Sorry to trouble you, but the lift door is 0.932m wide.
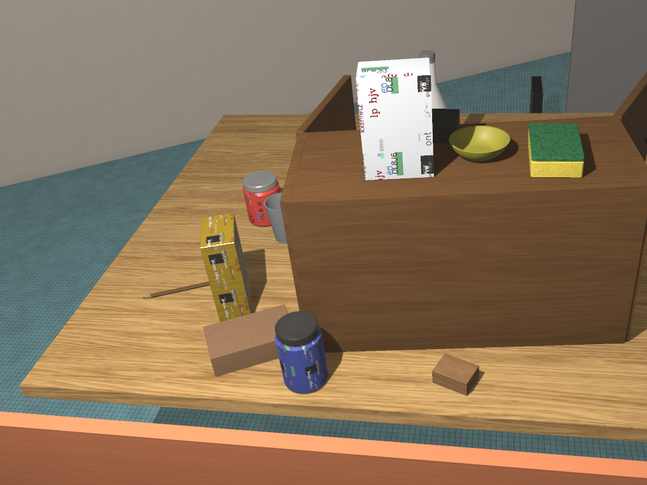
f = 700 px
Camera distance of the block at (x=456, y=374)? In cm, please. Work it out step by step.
Physical size ≈ 6.3 cm
Endpoints: (435, 366), (475, 381)
Size in pixels = √((475 − 435)² + (381 − 366)²) = 43 px
Depth = focal length × physical size ÷ size in pixels = 700 × 6.3 ÷ 43 = 102.6 cm
